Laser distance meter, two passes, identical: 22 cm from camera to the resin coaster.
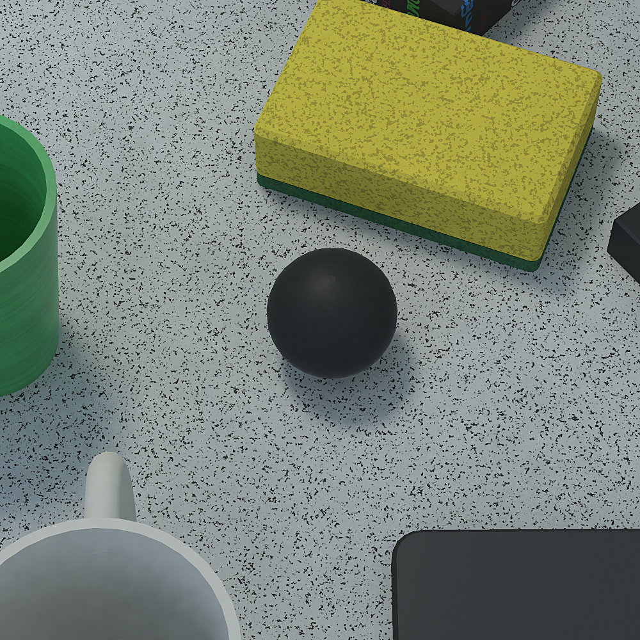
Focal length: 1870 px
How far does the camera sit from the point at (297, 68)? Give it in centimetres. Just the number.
64.9
